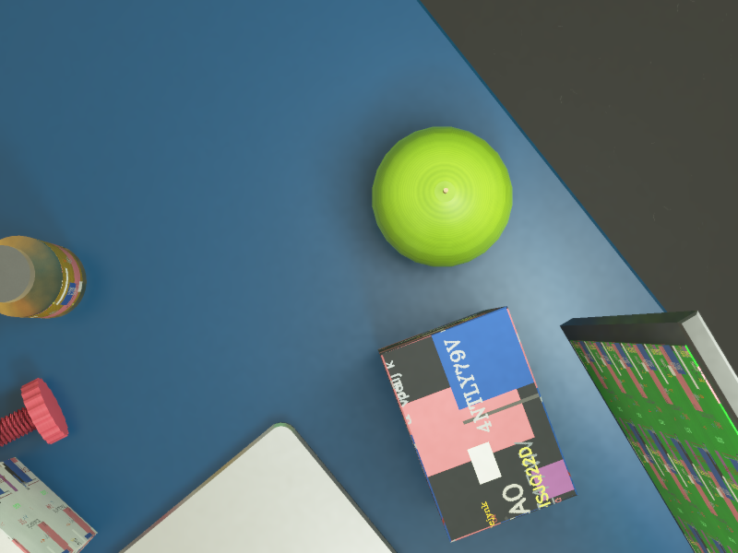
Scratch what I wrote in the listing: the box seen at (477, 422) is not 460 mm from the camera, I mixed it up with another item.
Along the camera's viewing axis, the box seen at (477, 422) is 829 mm out.
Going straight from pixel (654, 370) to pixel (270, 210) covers 390 mm.
